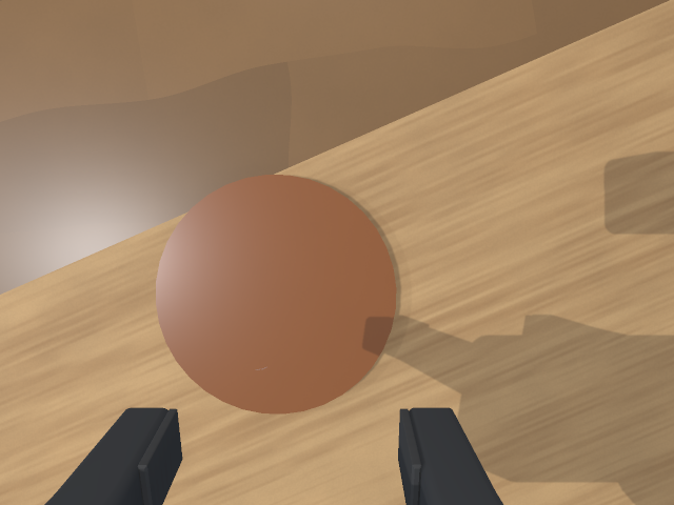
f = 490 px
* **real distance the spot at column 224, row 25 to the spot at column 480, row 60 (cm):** 10
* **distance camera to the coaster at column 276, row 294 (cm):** 19
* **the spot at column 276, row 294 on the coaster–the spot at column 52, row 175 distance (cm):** 10
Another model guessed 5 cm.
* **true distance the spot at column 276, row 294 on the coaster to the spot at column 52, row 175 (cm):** 10
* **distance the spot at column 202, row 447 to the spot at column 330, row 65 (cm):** 17
